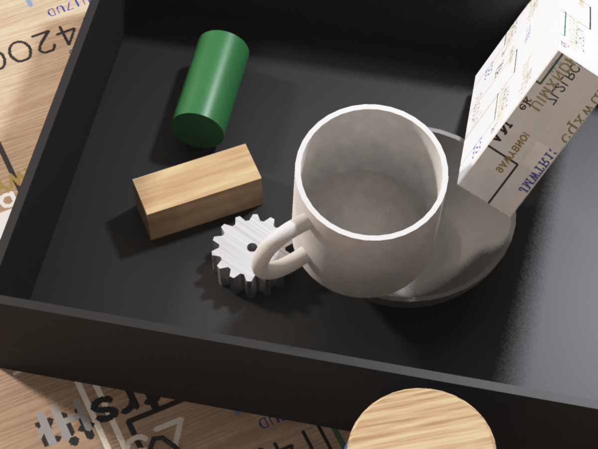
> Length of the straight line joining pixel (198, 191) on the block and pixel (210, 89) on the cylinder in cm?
7.7
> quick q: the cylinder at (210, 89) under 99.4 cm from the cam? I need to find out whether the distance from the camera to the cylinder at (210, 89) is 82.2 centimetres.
no
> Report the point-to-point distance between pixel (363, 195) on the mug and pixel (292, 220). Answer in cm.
9.3
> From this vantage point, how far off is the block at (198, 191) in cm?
116.4
